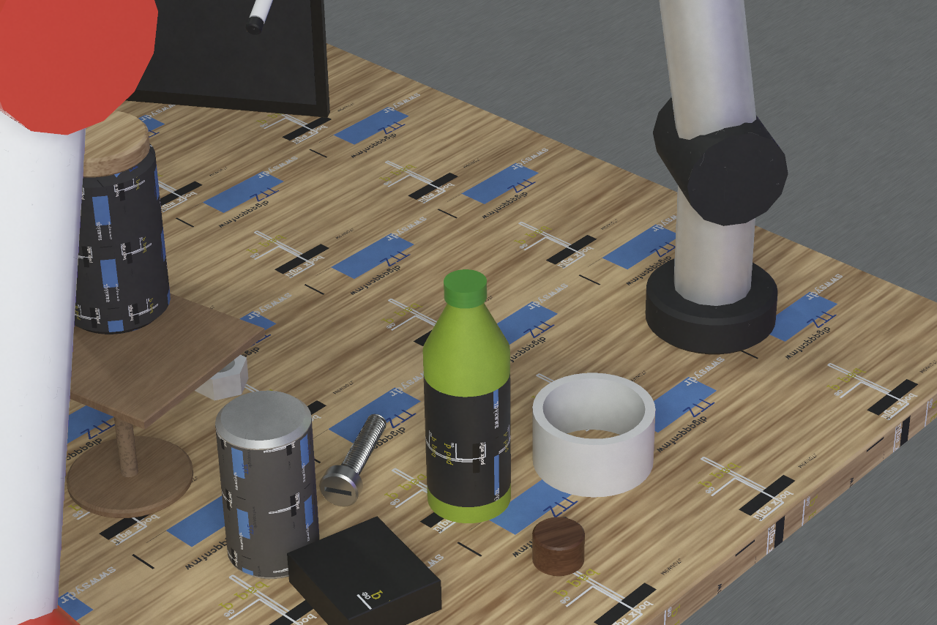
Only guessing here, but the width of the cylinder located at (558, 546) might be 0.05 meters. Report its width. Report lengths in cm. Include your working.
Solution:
Depth ≈ 156.9 cm
Edges: (532, 546), (584, 546)
Size in pixels = 584 − 532 = 52 px
Focal length ≈ 2240 px
Actual size = depth × size in pixels / focal length = 156.9 × 52 / 2240 = 3.6 cm
